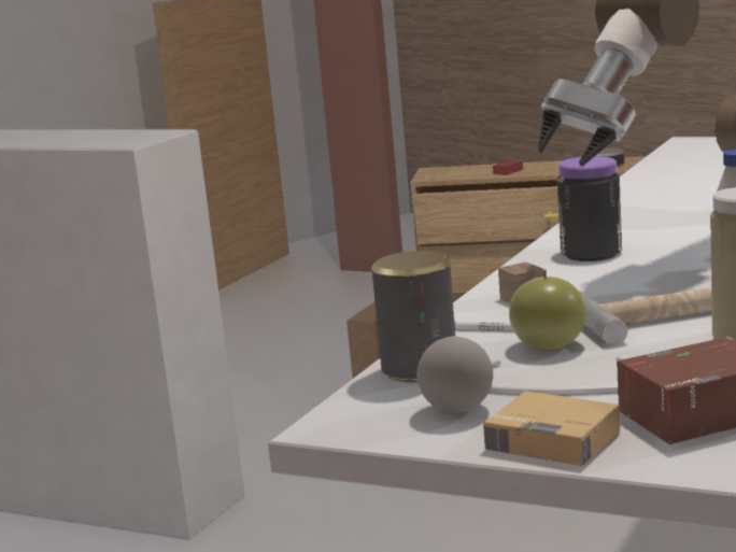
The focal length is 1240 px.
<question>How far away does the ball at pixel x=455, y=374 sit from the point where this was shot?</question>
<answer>I'd estimate 104.6 cm.</answer>
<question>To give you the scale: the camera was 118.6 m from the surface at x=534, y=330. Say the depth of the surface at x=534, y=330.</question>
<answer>About 118.6 cm, going by the photo. Is 118.6 m a typo?</answer>
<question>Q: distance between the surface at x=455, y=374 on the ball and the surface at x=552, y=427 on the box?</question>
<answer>Looks like 11 cm.</answer>
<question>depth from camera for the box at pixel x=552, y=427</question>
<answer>Its depth is about 97 cm.</answer>
